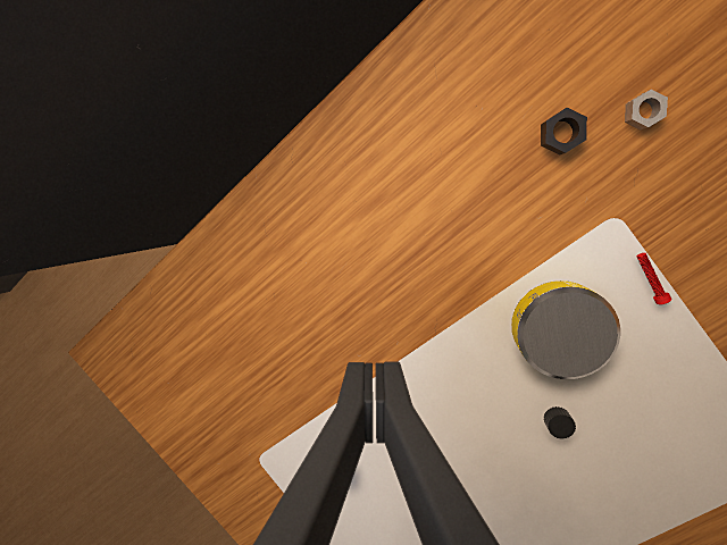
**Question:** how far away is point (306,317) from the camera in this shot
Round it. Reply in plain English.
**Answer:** The depth of point (306,317) is 43 centimetres.

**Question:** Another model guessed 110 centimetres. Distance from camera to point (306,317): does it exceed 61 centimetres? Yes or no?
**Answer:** No

